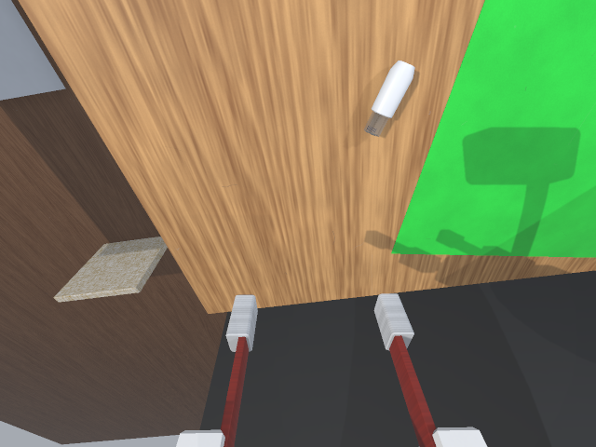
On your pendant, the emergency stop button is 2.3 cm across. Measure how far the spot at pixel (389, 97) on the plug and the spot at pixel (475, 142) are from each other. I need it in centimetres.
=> 9.4
